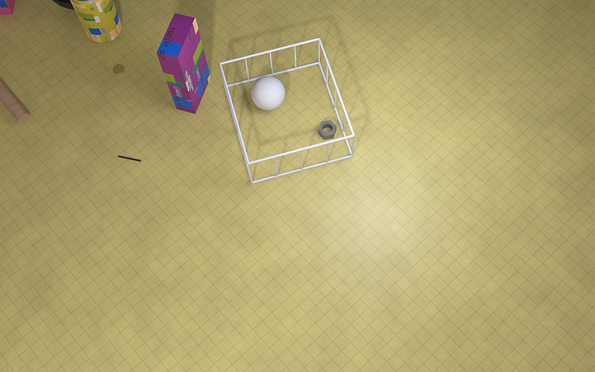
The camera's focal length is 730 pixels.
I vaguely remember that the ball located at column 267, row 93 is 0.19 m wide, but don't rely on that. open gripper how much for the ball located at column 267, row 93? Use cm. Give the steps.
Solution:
Distance from the camera ≈ 139.9 cm
Edges: (256, 81), (280, 105)
Span in pixels = √((280 - 256)² + (105 - 81)²) = 34 px
True span = distance from the camera · span in pixels / focal length = 139.9 · 34 / 730 = 6.5 cm
